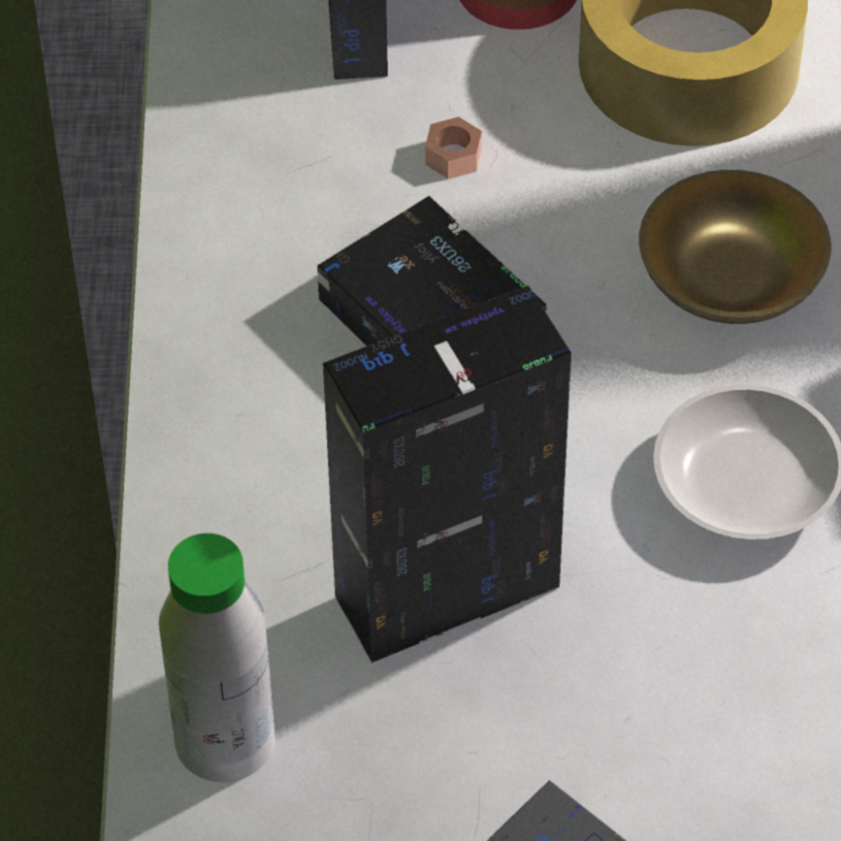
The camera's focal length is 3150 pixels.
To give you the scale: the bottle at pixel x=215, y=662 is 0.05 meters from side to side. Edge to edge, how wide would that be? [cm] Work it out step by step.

Actual size ≈ 5.0 cm (as stated)
So the width is 5.0 cm.
